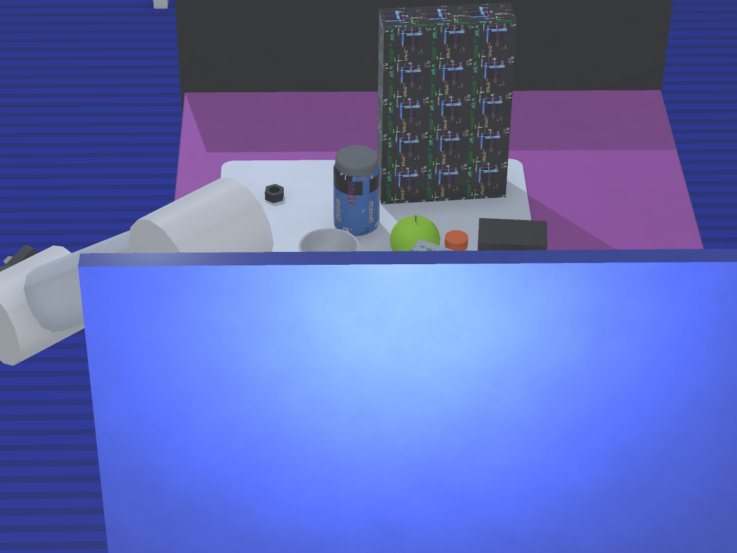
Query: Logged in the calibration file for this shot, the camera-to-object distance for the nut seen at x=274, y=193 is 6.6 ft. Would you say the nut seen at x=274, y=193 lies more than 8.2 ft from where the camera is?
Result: No
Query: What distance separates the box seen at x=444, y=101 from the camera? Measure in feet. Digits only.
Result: 6.4
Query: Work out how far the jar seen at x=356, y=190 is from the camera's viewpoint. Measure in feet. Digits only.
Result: 6.3
